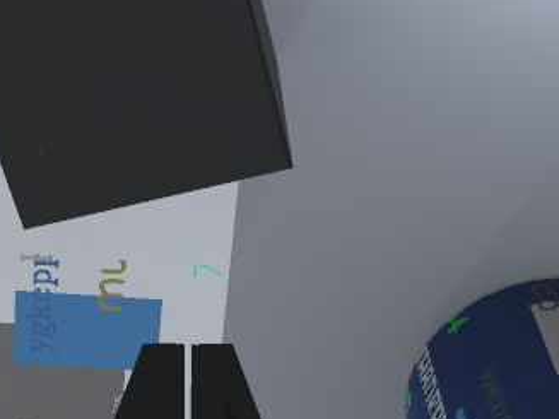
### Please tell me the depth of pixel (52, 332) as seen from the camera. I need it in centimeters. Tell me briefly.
Estimated at 26.8 centimeters.

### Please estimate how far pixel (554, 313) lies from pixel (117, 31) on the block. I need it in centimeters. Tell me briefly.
9.8 centimeters

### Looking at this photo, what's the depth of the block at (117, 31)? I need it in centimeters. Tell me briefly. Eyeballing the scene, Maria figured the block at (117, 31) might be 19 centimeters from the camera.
Looks like 19.7 centimeters.

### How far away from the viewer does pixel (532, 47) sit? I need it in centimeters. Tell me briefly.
24.6 centimeters, roughly.

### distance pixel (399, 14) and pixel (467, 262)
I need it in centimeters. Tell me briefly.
Approximately 5 centimeters.

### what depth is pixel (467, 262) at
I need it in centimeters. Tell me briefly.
Its depth is about 26.6 centimeters.

